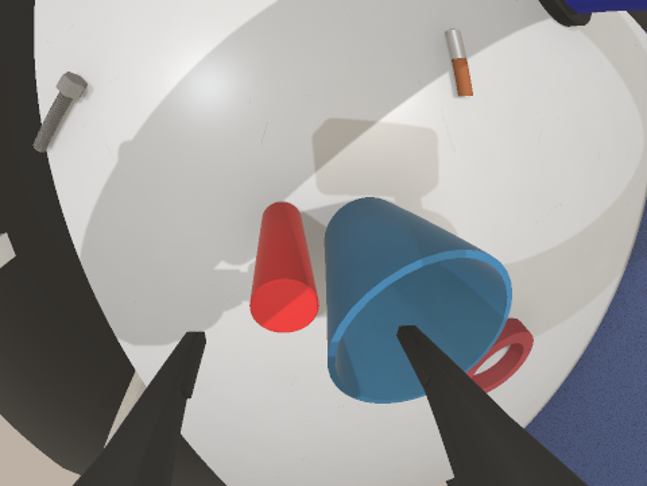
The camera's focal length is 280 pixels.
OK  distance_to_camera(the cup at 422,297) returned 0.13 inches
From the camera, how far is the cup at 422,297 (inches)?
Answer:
Roughly 6.4 inches. The 0.13 inches figure must have the wrong number or unit.
